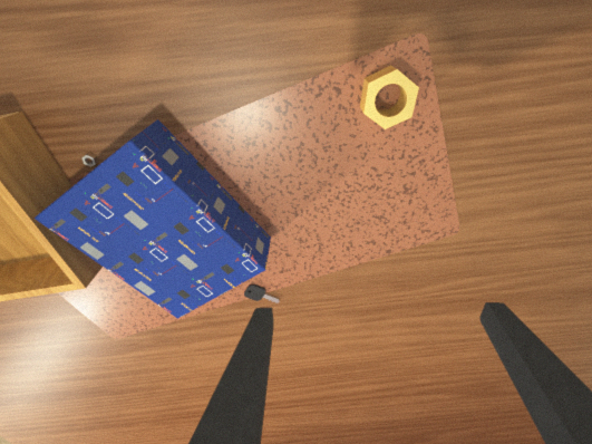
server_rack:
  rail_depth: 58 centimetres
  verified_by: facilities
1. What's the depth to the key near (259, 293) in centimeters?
38 centimetres
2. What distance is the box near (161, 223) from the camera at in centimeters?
27 centimetres
